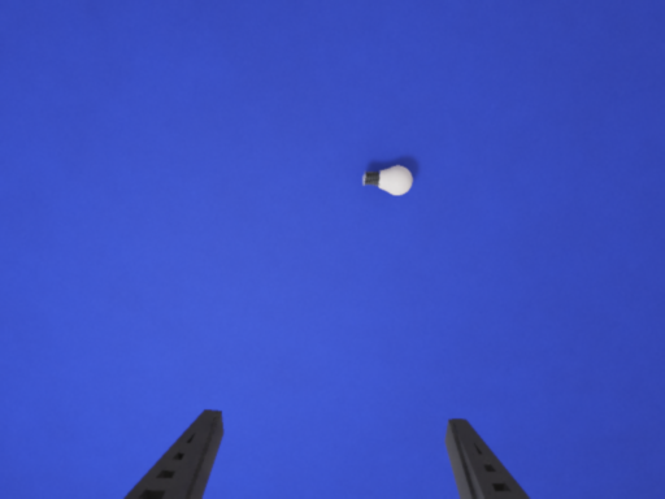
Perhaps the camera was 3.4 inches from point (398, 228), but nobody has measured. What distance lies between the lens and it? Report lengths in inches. I'd estimate 15.3 inches.
